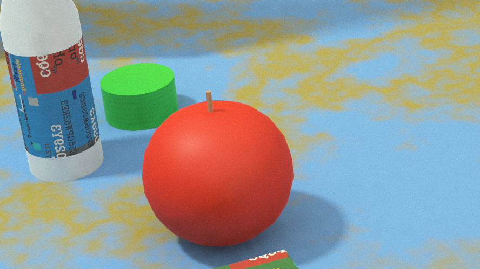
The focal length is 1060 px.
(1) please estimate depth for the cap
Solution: about 24.2 in
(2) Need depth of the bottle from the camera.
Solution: about 21.5 in
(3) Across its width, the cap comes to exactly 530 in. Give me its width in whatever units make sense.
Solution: That 530 in doesn't fit this picture. I'd estimate 1.7 in.
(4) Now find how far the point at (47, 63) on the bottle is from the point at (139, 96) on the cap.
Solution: about 3.2 in
